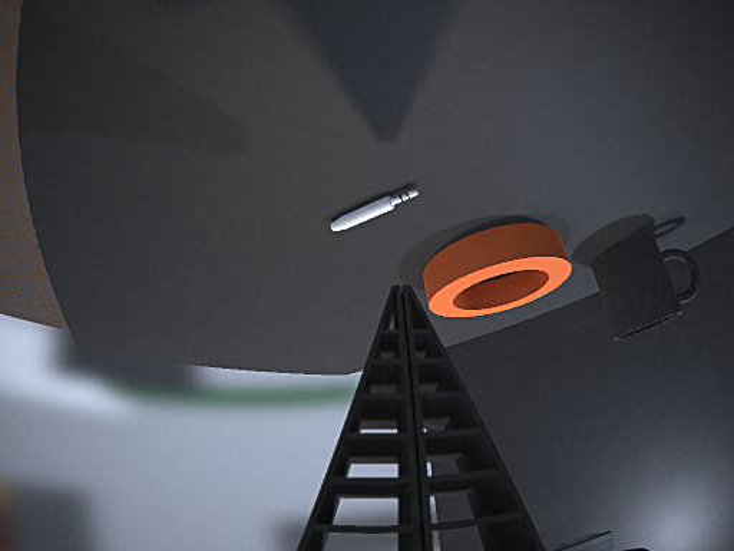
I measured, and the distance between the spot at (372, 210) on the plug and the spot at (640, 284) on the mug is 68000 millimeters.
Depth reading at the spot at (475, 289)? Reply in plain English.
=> 272 millimeters or so.
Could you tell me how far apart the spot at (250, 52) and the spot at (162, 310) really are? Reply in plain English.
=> My estimate is 251 millimeters.
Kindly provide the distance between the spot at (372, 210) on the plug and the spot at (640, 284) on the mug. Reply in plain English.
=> That 68000 millimeters doesn't fit this picture. I'd estimate 235 millimeters.
